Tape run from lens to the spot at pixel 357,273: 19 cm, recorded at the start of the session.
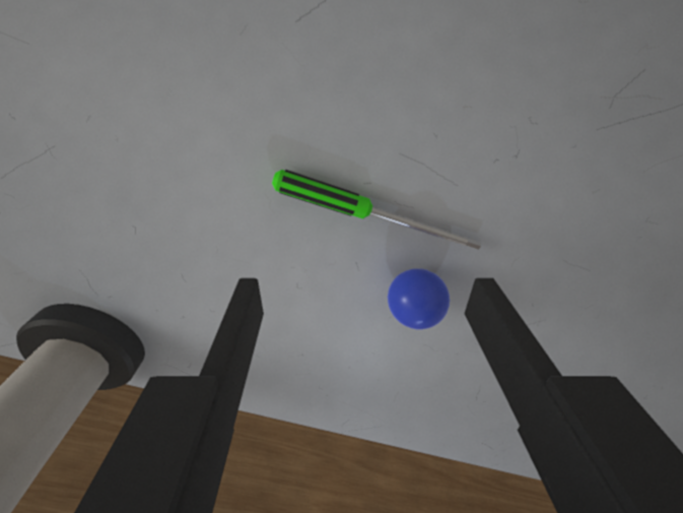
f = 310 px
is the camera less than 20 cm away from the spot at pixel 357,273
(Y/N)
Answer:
Y.
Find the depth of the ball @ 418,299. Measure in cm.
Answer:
16 cm.
